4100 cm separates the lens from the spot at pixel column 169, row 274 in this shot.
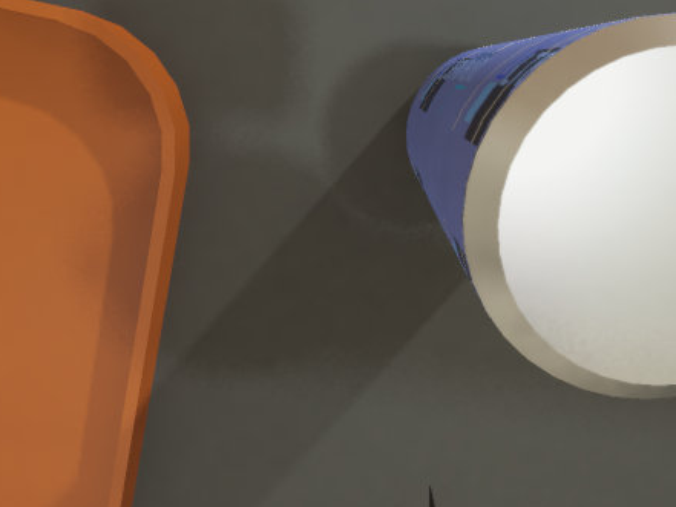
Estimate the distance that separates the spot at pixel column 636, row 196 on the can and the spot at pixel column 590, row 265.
1.1 cm
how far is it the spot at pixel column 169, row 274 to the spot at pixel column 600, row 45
17.5 cm
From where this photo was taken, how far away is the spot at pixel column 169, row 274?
That 4100 cm doesn't fit this picture. I'd estimate 23.2 cm.
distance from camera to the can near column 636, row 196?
8.8 cm
